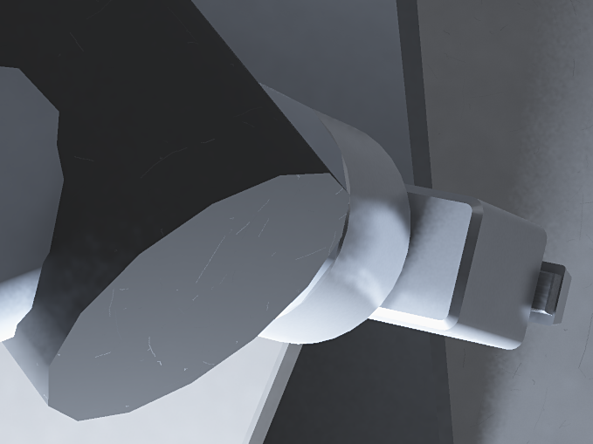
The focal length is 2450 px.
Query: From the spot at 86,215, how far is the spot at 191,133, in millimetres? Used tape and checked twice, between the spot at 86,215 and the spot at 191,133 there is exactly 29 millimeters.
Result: 29 millimeters.
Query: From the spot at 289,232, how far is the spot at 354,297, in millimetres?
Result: 87 millimeters.
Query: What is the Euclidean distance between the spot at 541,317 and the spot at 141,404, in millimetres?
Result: 158 millimeters.
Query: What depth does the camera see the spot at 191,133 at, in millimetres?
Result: 525 millimeters.
